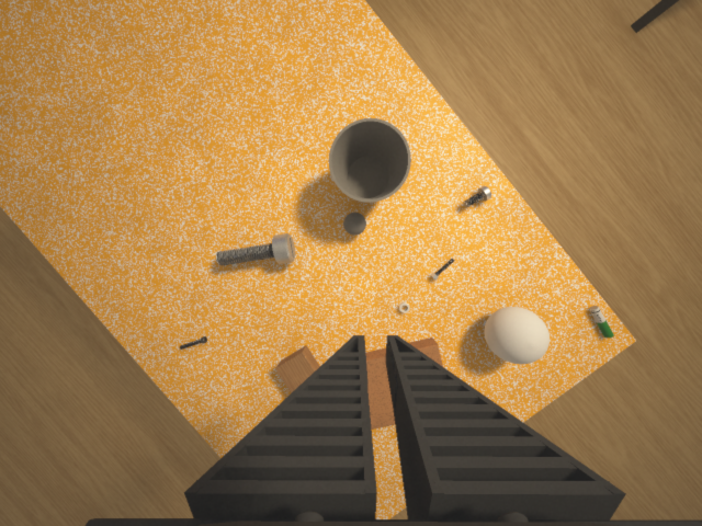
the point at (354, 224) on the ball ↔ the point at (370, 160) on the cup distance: 0.09 m
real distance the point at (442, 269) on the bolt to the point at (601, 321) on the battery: 0.216 m
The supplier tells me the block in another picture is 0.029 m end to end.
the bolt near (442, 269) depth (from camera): 0.357 m
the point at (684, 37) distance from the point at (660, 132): 0.388 m
